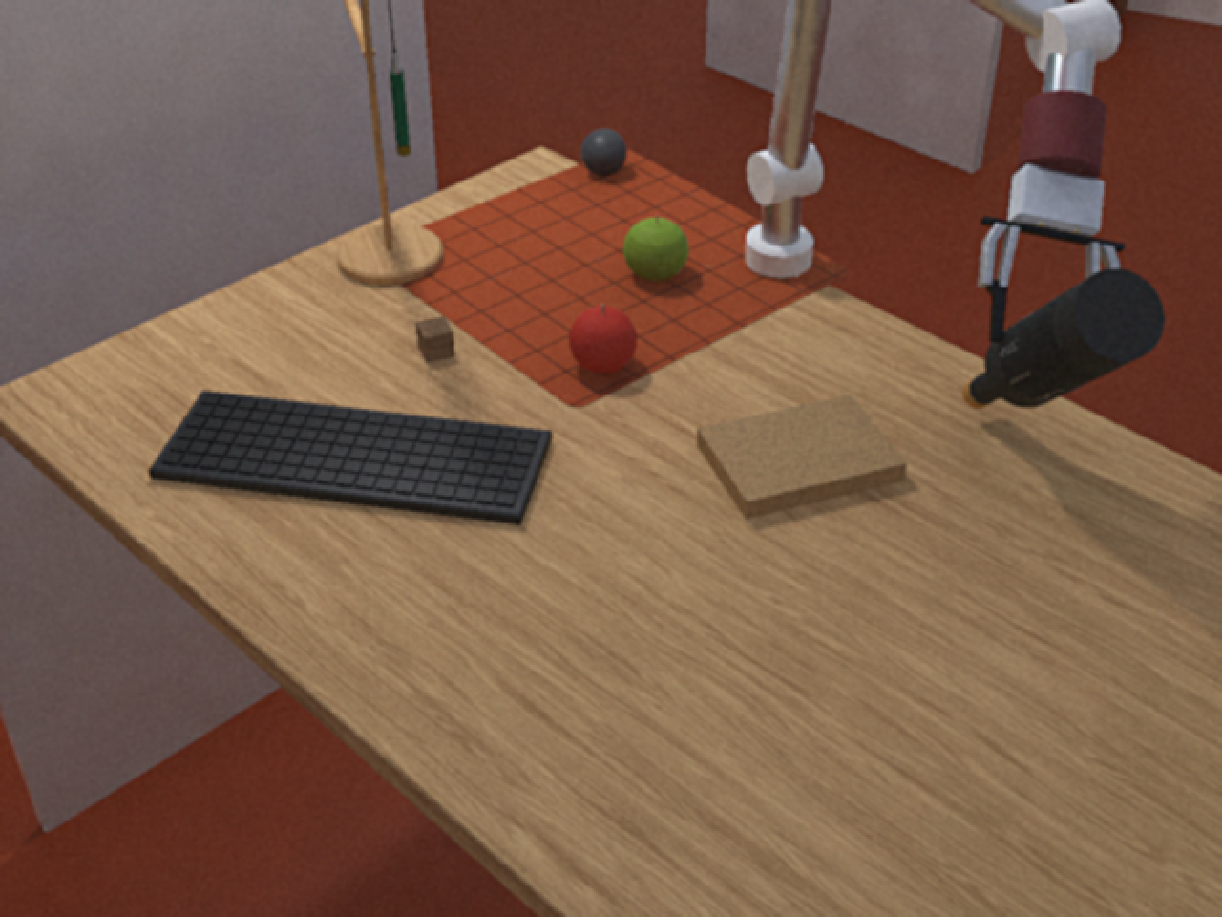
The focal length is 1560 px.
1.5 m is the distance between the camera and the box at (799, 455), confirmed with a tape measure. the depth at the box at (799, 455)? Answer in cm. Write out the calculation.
Depth = 150.0 cm (your figure)
No estimate is needed, so the answer is 150.0 cm.
